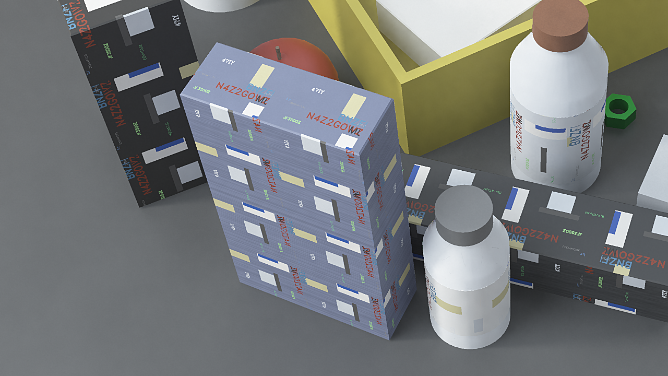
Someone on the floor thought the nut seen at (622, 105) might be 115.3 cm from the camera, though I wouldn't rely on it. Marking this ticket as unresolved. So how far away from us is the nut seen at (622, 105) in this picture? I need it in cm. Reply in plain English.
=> That's 85.6 cm.
